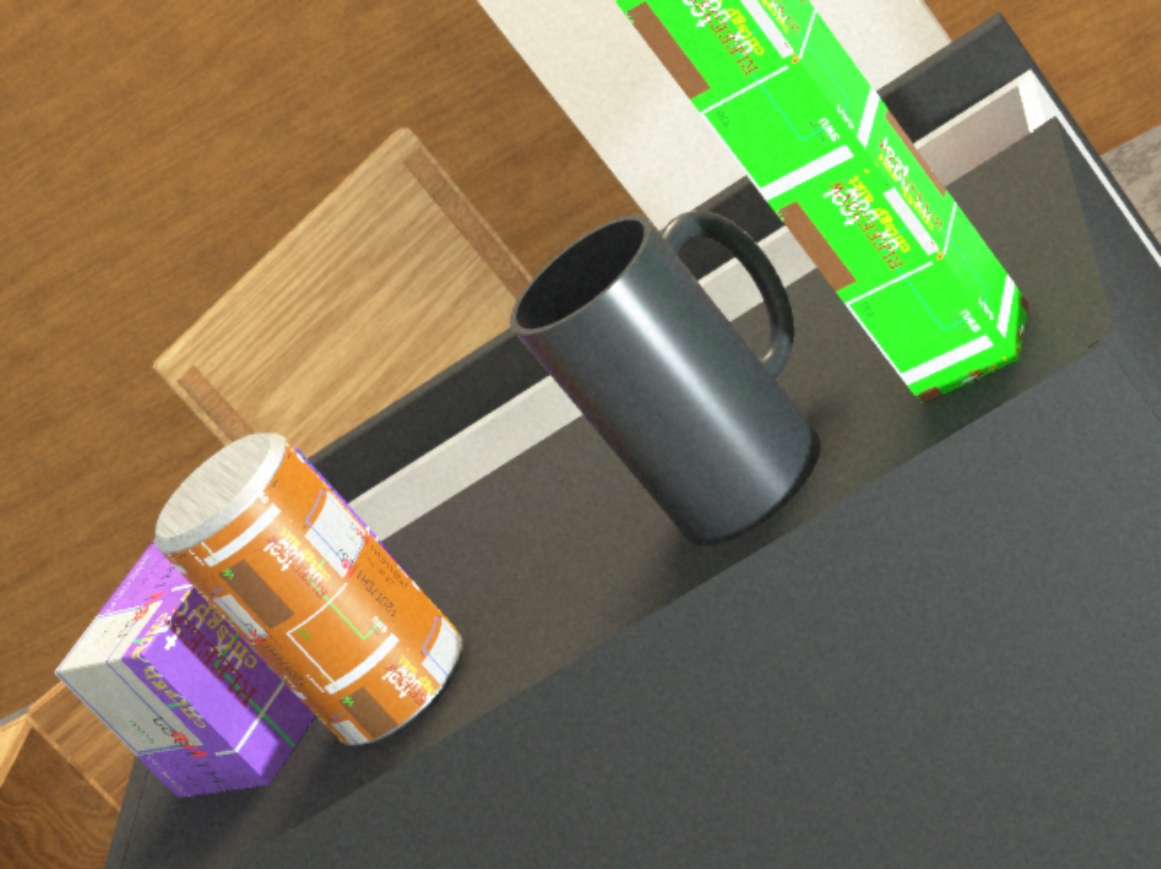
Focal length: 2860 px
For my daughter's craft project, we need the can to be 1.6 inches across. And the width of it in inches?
2.6 inches
